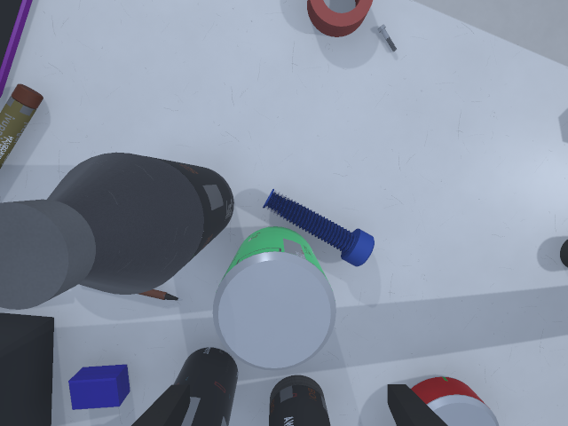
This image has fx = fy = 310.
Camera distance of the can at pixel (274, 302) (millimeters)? 182
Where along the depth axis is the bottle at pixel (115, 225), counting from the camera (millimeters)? 111
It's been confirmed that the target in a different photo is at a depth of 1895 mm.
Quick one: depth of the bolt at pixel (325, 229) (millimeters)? 267
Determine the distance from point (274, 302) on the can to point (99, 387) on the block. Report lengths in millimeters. 210
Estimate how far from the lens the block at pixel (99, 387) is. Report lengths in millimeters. 276
